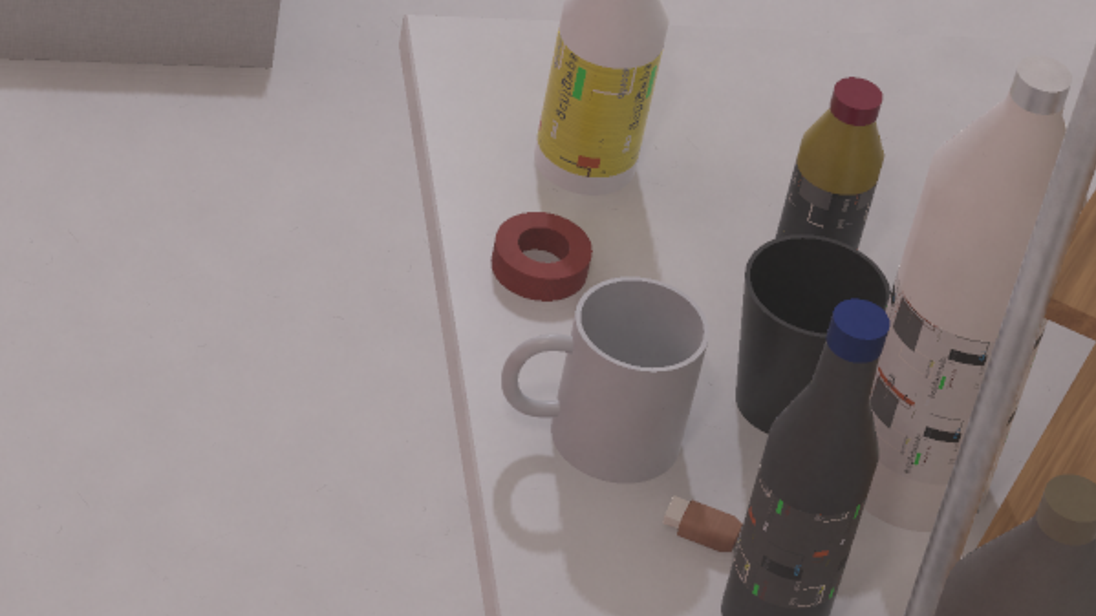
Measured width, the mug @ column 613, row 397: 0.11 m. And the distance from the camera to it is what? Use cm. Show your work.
Physical span = 11.0 cm (as stated)
Edges: (556, 444), (696, 305)
Span in the image = √((696 - 556)² + (444 - 305)²) = 197 px
Focal length ≈ 3370 px
Depth = focal length · physical span / span in the image = 3370 · 11.0 / 197 = 188.2 cm
